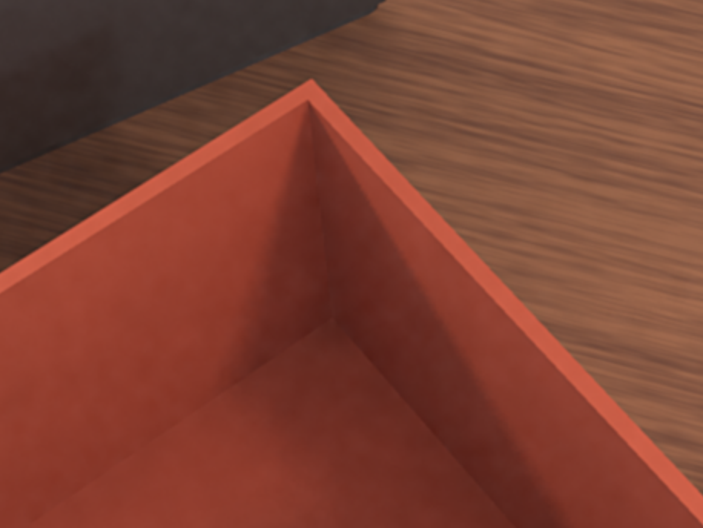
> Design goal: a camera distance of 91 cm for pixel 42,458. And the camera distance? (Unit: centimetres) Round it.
72
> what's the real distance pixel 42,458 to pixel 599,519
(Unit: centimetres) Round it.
23
